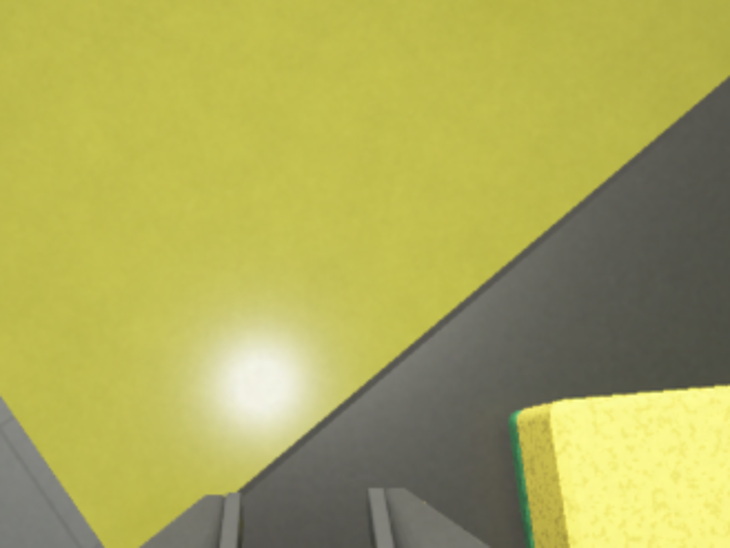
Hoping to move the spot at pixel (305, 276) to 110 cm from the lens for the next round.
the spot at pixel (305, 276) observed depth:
108 cm
